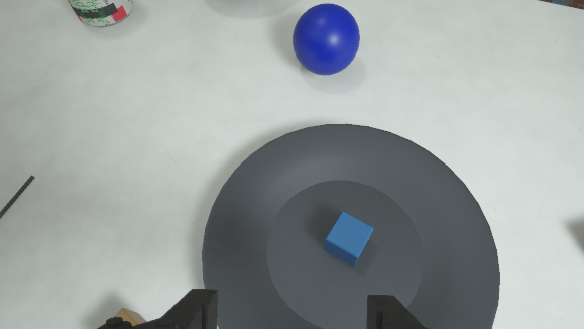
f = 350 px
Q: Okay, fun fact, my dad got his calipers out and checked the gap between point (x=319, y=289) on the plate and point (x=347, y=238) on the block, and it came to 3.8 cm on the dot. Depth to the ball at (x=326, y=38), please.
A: The camera is separated from the ball at (x=326, y=38) by 27.4 cm.
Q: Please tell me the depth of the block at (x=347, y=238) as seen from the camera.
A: The camera sees the block at (x=347, y=238) at a depth of 21.3 cm.
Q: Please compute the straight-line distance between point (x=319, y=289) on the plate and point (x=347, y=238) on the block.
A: Point (x=319, y=289) on the plate and point (x=347, y=238) on the block are 3.8 cm apart.
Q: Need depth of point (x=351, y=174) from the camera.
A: The distance from the camera to point (x=351, y=174) is 26 cm.
